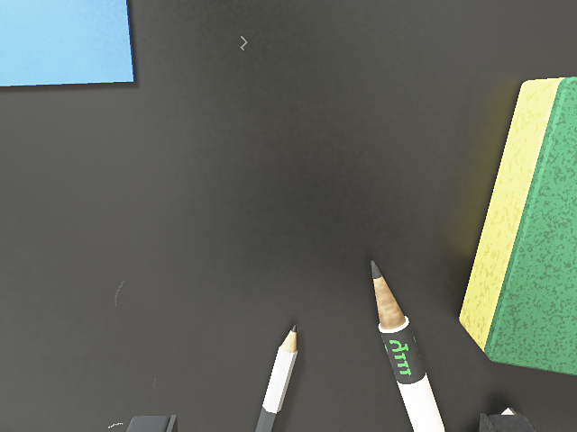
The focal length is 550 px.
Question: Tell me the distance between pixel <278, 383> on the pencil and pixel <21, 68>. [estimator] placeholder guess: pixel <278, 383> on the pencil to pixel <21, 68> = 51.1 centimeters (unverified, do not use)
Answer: 17.2 centimeters.

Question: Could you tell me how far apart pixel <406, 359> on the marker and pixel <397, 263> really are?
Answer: 4.2 centimeters.

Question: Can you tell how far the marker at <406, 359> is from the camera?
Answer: 23.9 centimeters.

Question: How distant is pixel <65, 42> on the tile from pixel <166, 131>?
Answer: 5.2 centimeters.

